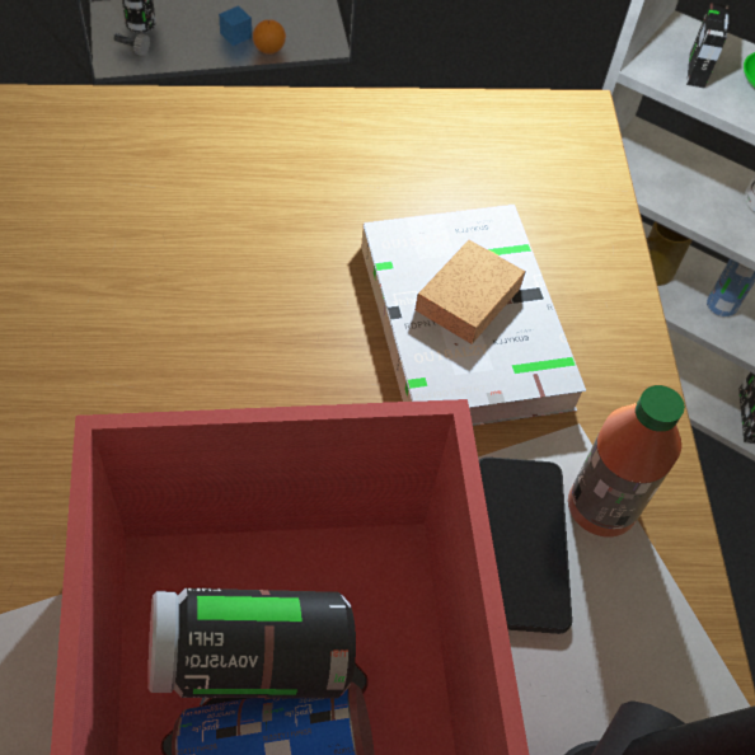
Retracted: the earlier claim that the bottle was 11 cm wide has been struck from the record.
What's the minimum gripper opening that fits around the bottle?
The width across the bottle works out to 5.6 cm.
